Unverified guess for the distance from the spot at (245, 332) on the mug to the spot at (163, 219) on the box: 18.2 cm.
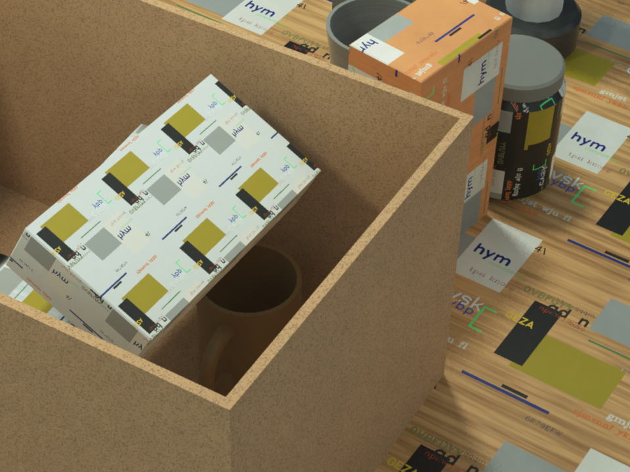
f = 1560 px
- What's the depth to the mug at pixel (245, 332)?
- 97.3 cm.
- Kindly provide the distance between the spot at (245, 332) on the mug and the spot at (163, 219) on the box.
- 13.6 cm.
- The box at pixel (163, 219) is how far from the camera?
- 86.2 cm.
